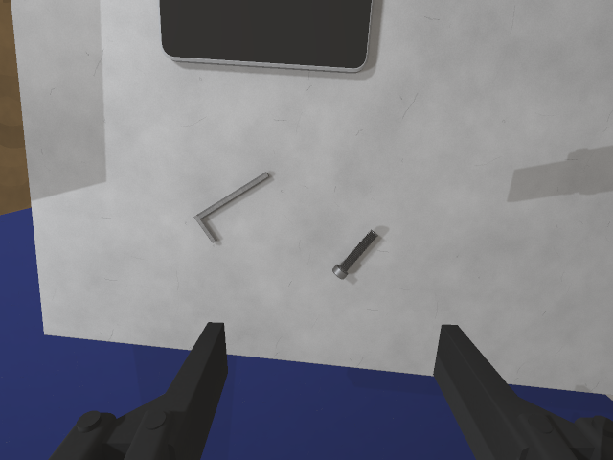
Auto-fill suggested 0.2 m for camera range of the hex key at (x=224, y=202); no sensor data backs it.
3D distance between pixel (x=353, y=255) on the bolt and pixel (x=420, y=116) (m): 0.11
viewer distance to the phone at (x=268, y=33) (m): 0.21
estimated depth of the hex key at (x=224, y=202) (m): 0.25
